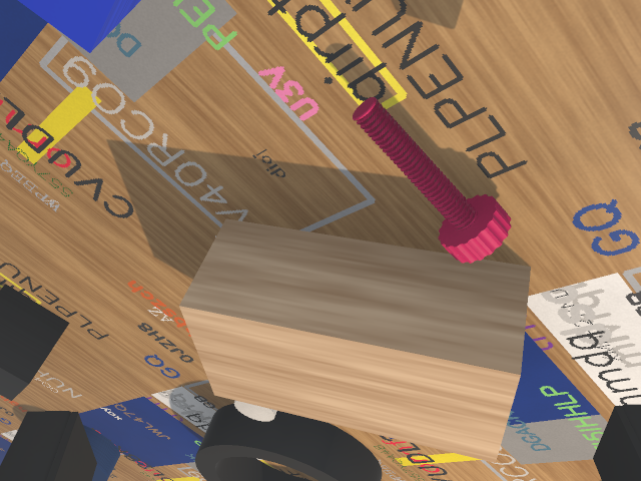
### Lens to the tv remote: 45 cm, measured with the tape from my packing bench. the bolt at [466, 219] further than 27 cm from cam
No

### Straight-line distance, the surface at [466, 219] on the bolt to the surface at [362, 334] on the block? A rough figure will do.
4 cm

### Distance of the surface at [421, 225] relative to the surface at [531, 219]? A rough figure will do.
3 cm

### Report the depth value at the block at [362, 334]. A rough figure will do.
18 cm

